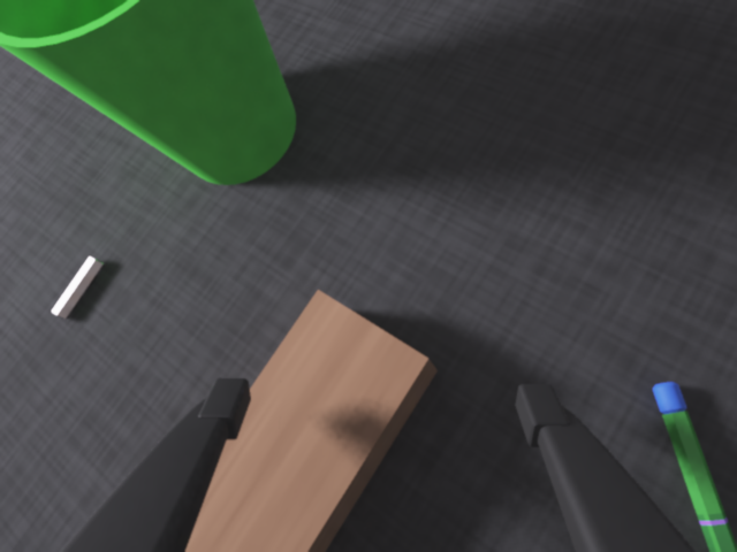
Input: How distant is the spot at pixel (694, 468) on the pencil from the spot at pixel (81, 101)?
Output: Around 326 mm
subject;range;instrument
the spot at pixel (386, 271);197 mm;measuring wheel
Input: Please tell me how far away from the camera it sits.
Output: 197 mm
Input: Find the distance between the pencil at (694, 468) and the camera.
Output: Around 145 mm
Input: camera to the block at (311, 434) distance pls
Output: Around 157 mm
